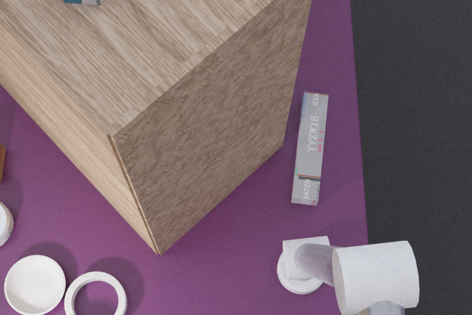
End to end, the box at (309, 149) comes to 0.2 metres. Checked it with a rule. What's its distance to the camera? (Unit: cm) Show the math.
Real size ≈ 20.0 cm (given)
Opposite edges: (304, 204), (316, 93)
Apparent size = √((316 − 304)² + (204 − 93)²) = 112 px
Focal length ≈ 830 px
Depth = focal length × real size ÷ apparent size = 830 × 20.0 ÷ 112 = 148.2 cm
